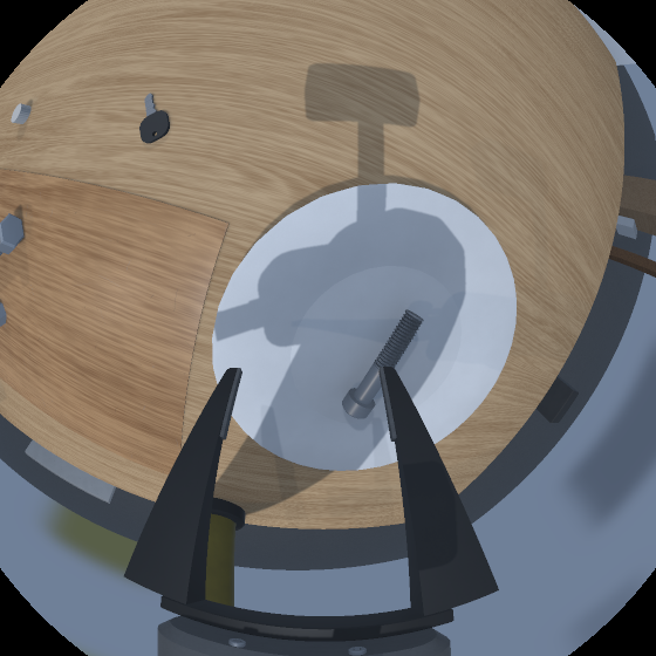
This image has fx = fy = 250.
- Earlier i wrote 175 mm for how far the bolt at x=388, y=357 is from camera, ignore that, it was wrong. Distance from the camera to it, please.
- 179 mm
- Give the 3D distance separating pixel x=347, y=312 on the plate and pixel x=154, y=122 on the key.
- 197 mm
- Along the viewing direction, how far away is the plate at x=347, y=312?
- 178 mm
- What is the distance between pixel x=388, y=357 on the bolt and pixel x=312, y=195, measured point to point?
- 123 mm
